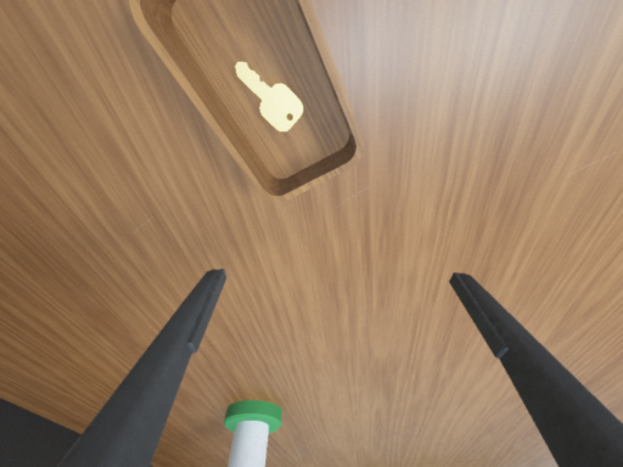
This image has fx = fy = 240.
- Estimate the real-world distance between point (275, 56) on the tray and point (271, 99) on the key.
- 19 mm
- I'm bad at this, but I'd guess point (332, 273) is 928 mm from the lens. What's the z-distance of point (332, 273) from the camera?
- 207 mm
